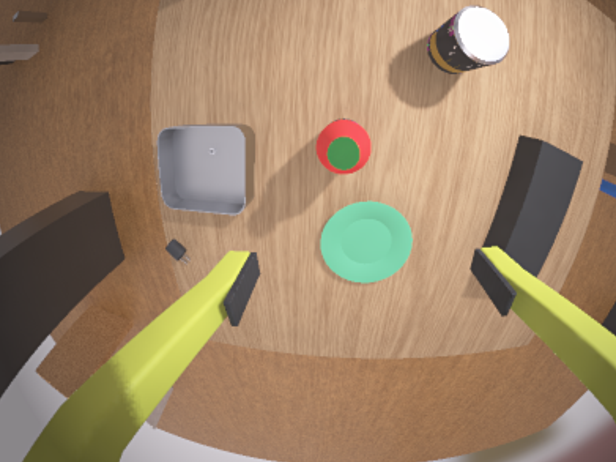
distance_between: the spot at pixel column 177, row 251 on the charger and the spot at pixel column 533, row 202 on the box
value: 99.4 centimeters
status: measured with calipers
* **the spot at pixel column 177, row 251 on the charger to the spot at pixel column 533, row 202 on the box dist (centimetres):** 99.4
